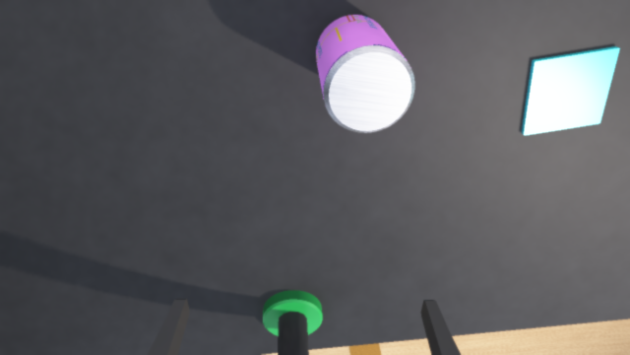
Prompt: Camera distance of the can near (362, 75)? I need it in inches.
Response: The distance from the camera to the can near (362, 75) is 12.7 in.

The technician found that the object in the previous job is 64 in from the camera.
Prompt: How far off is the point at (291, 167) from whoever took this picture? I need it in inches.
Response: Along the camera's viewing axis, the point at (291, 167) is 19.5 in out.

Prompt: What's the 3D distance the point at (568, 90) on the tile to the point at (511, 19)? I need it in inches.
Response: The point at (568, 90) on the tile and the point at (511, 19) are 4.3 in apart.

